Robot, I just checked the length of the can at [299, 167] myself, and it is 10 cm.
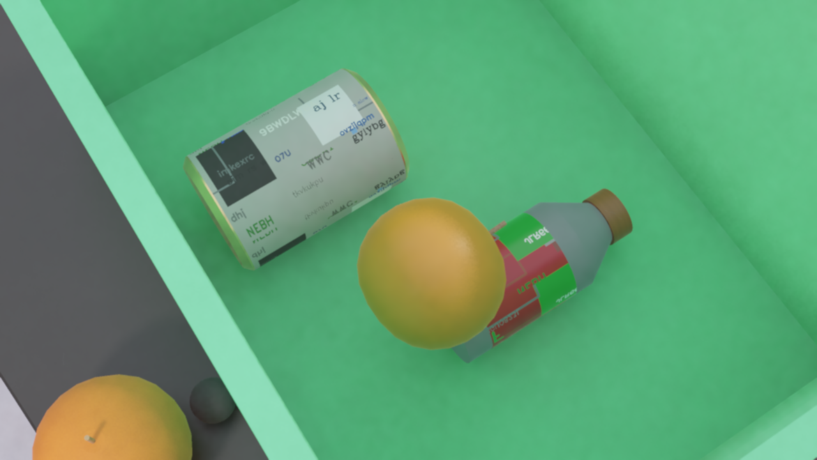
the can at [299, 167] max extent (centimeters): 10
